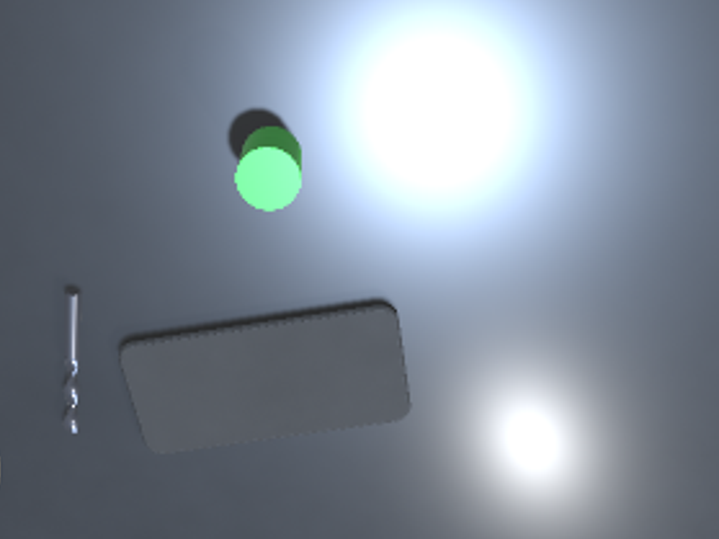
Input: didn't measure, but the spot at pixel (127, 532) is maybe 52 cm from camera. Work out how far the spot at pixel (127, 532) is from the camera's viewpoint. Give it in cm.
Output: I'd say 50 cm.
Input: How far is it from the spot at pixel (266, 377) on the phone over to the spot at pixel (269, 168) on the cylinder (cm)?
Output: My estimate is 12.2 cm.
